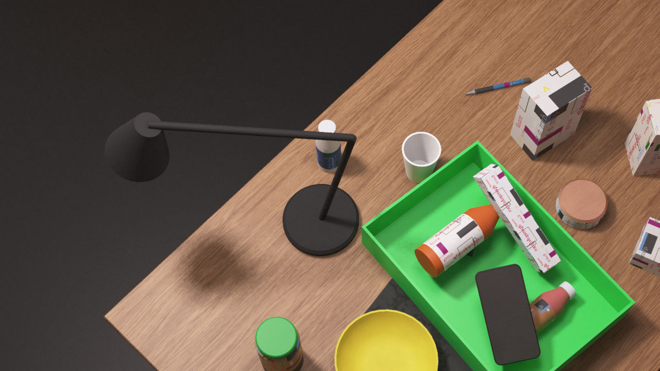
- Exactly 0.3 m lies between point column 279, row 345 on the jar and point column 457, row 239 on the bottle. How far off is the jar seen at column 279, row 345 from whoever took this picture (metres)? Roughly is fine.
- About 1.3 m
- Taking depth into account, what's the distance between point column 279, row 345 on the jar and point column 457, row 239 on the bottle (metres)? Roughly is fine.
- 0.3 m
